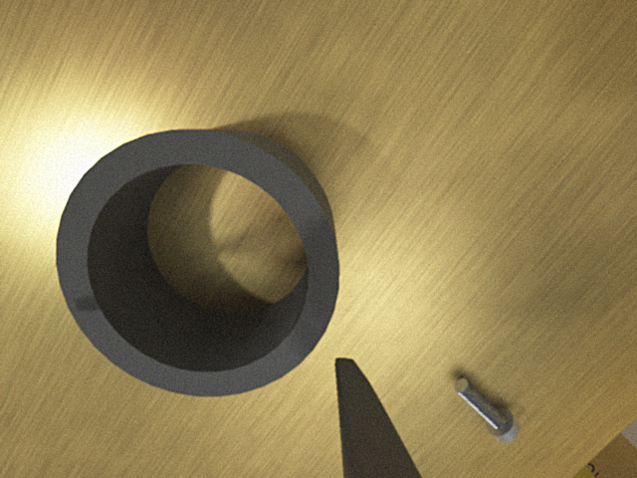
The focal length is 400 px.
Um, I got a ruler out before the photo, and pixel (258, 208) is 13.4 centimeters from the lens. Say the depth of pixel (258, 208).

13.4 centimeters.

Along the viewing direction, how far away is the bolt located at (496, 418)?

14.6 centimeters.

